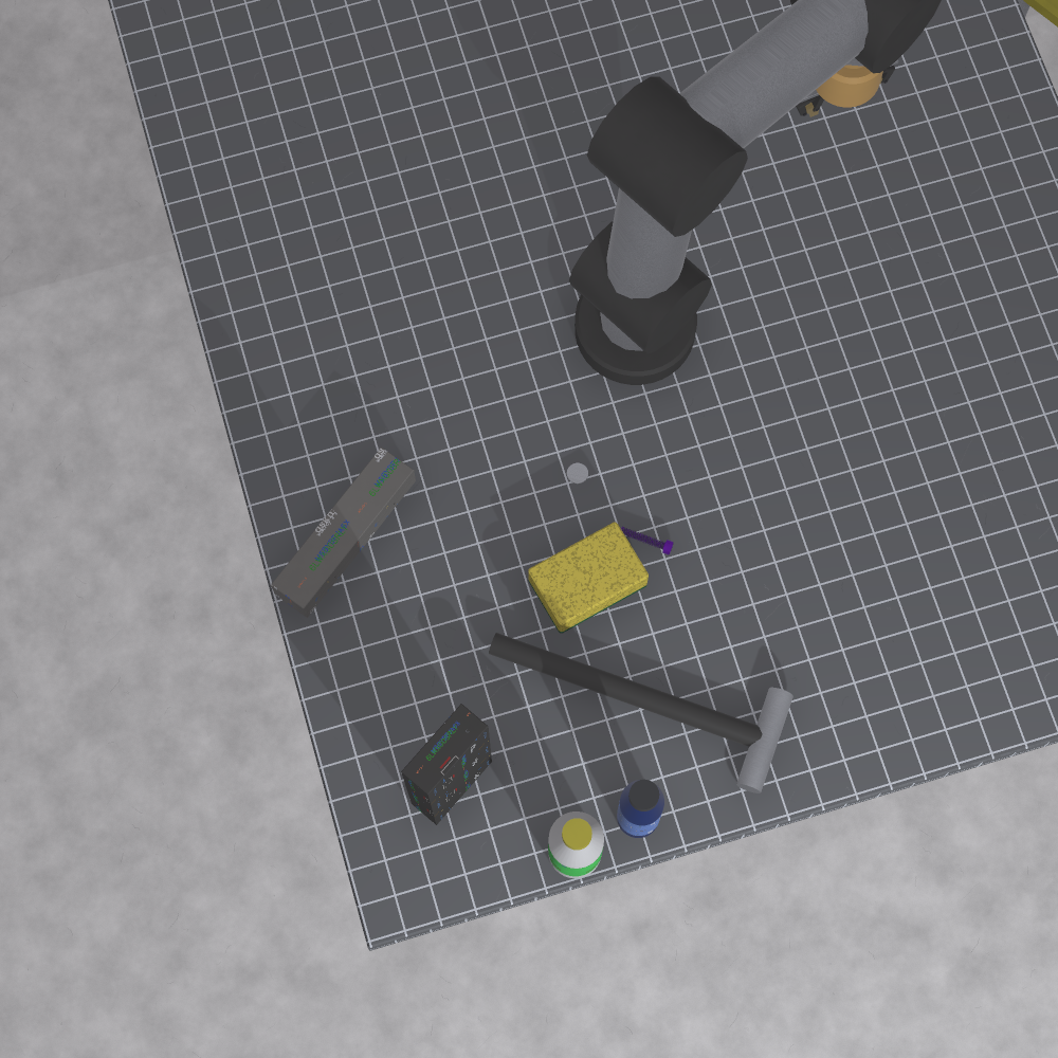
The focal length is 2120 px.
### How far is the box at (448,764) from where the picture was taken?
Approximately 2.06 m.

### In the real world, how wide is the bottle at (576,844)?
Somewhere near 0.06 m.

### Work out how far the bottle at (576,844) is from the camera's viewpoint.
Somewhere near 2.1 m.

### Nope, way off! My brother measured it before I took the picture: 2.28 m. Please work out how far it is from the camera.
From what you told me, 2.28 m.

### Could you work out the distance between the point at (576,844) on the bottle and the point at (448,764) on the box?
0.17 m

